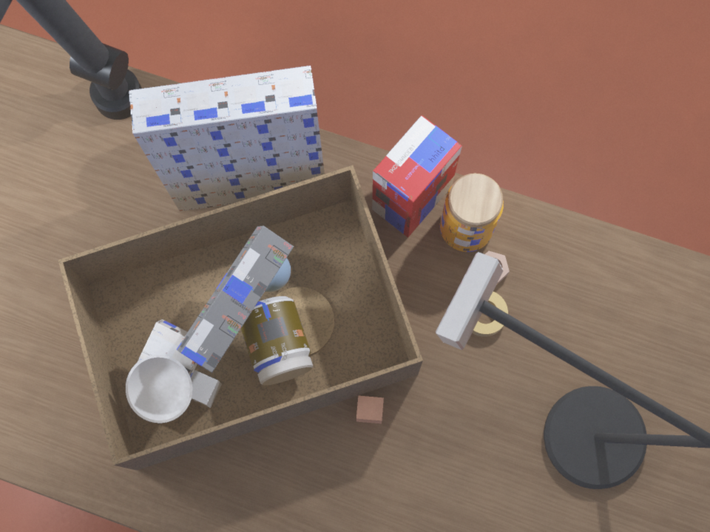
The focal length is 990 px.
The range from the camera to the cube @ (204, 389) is 1.25 meters.
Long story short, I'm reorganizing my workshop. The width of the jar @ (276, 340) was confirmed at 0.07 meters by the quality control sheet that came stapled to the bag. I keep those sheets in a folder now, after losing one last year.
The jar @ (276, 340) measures 0.07 meters across.
